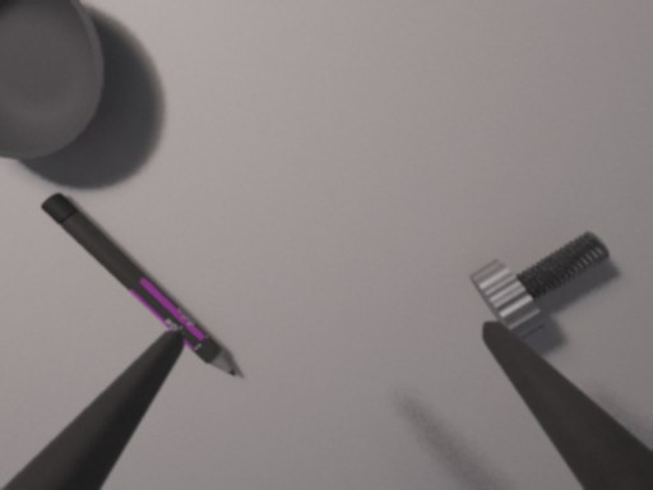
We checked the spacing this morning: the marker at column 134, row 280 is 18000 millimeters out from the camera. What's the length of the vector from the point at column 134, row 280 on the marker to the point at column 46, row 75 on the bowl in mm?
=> 99 millimeters.
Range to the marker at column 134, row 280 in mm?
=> That 18000 millimeters doesn't fit this picture. I'd estimate 219 millimeters.
